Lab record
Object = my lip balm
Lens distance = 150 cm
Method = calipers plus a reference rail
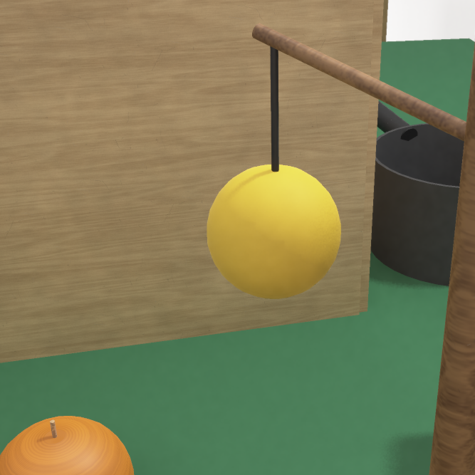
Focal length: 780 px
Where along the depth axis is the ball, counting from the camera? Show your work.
True size ≈ 5.5 cm
Opposite edges: (206, 231), (340, 231)
Size in pixels = 340 − 206 = 134 px
Depth = focal length × true size ÷ size in pixels = 780 × 5.5 ÷ 134 = 32.0 cm
